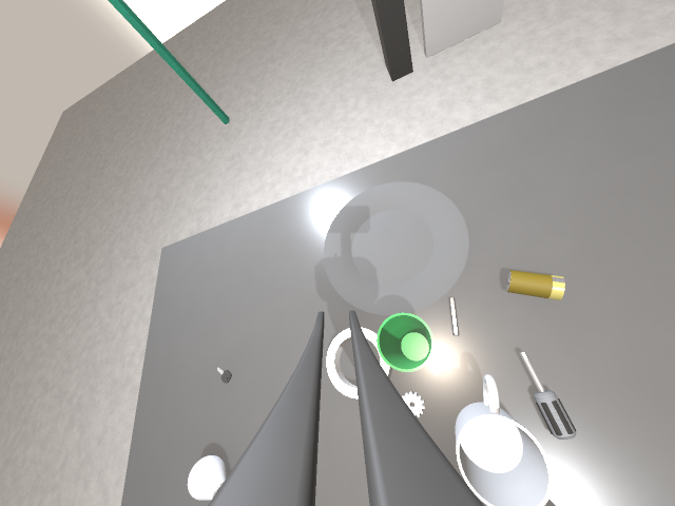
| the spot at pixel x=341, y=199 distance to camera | 580 millimetres |
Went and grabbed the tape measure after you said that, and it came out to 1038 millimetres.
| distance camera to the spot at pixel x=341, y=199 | 1038 millimetres |
